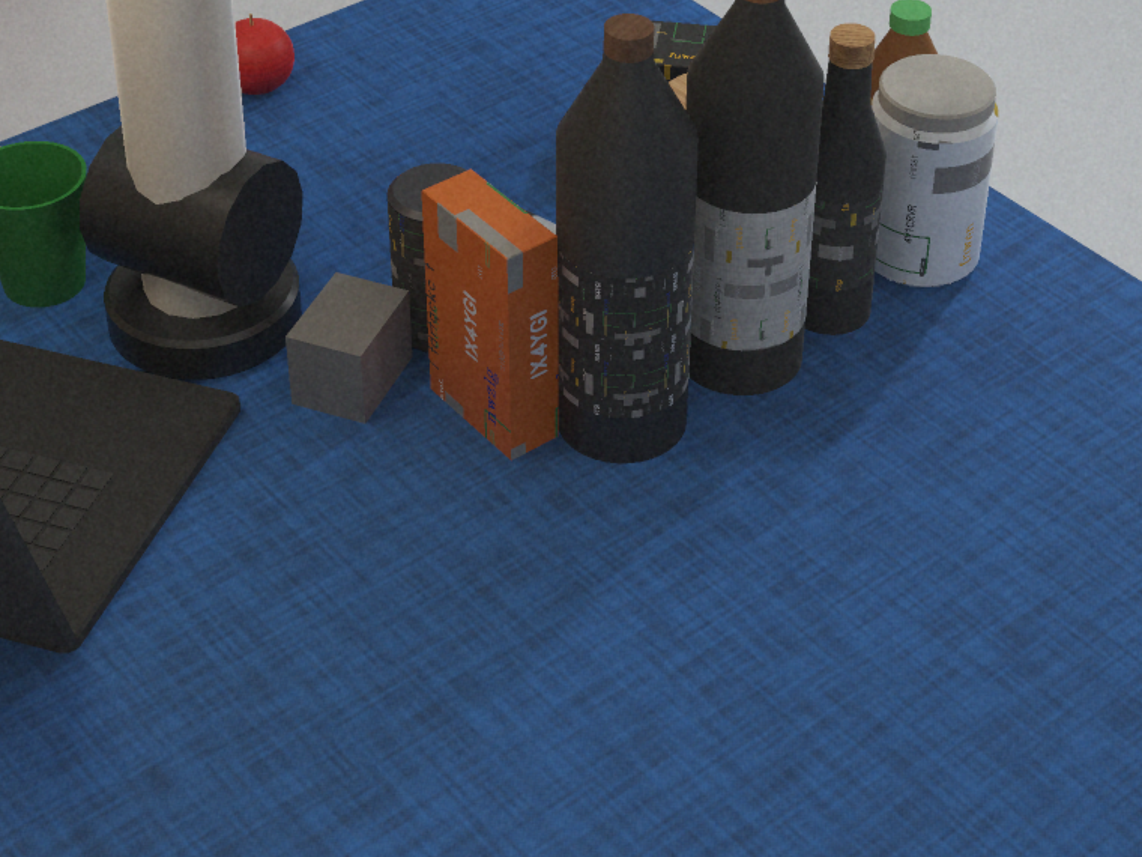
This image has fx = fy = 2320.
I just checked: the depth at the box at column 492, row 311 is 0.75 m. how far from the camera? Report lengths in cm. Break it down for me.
Distance from the camera = 75.0 cm, as given
There's nothing to calculate: the depth is 75.0 cm.
